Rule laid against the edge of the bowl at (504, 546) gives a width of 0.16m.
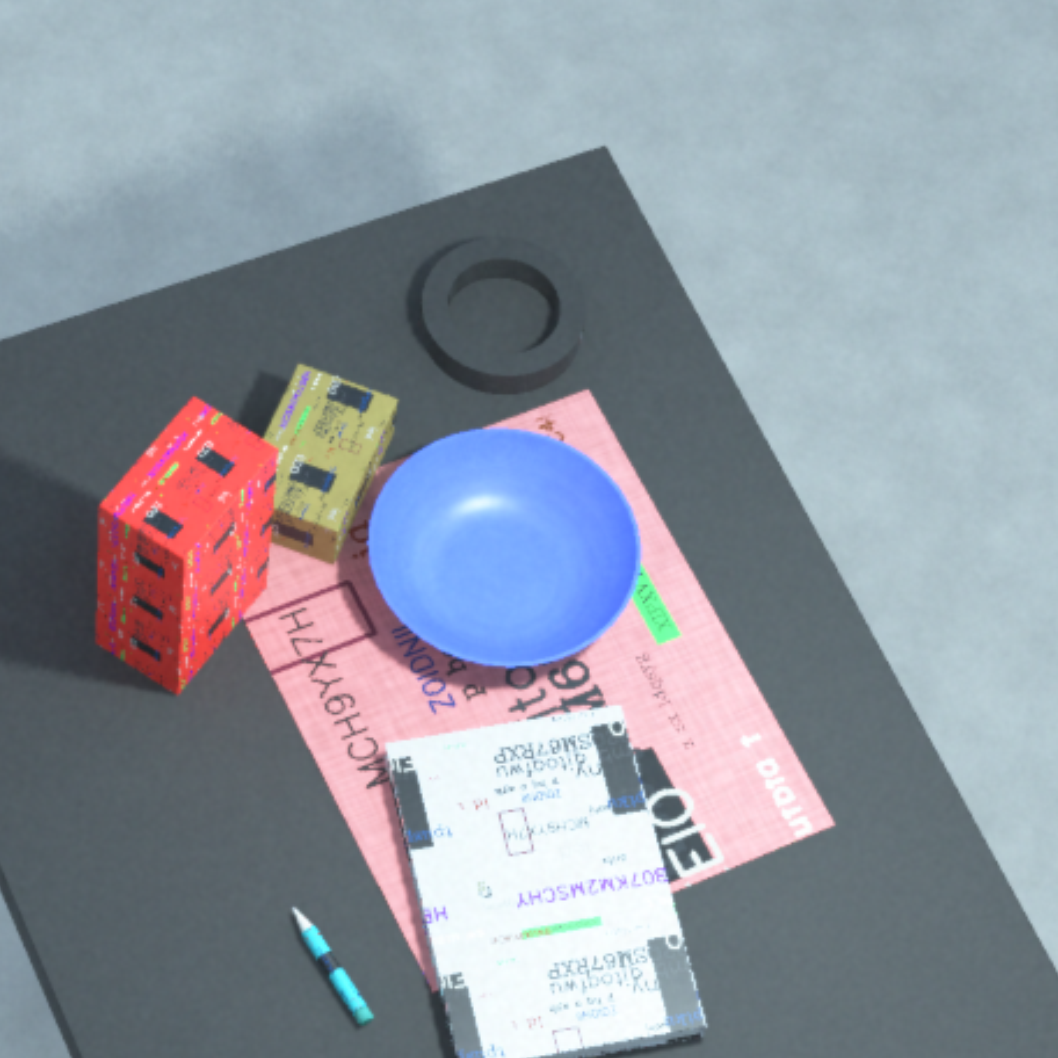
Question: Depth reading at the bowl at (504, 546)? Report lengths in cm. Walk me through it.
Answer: Physical size ~ 16.0 cm, as given
Endpoints: (370, 547), (639, 547)
Size in the image = 639 - 370 = 269 px
Focal length ~ 4370 px
Depth = focal length * physical size / size in the image = 4370 * 16.0 / 269 = 259.9 cm
